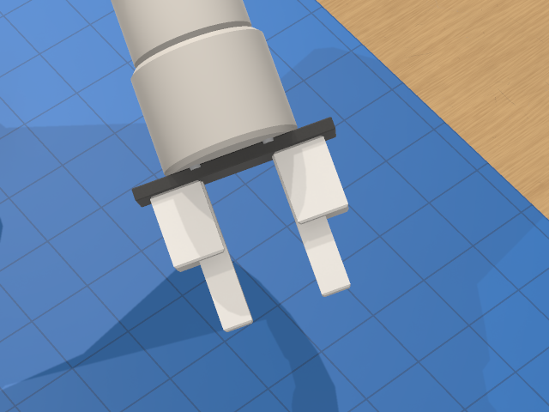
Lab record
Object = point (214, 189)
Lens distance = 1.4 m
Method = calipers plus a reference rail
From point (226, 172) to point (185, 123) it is 0.046 m.
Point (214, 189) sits 1.4 m from the camera.
